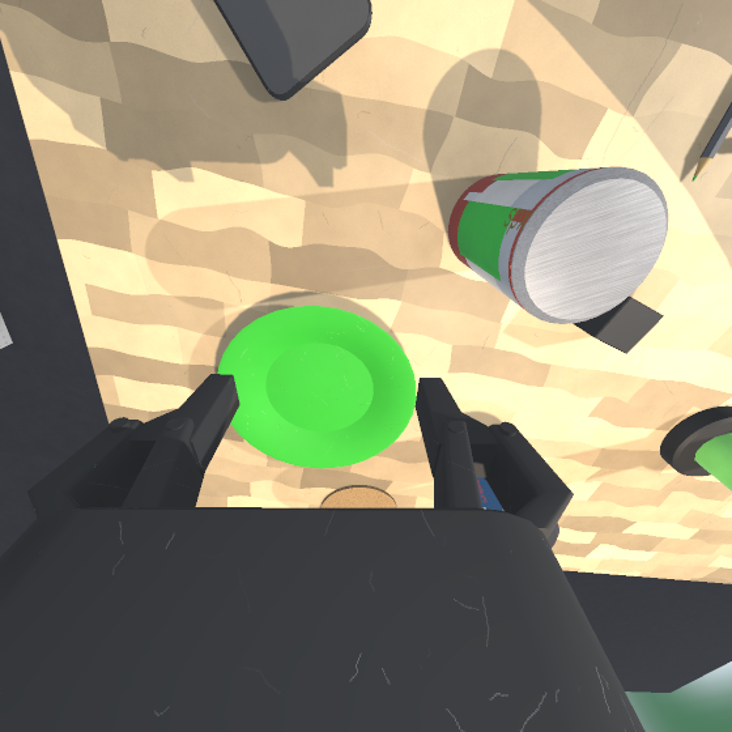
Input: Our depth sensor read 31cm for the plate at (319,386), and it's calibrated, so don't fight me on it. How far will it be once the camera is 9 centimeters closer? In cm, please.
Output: 22 centimeters.
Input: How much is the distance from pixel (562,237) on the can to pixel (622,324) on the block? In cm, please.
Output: Approximately 16.8 centimeters.
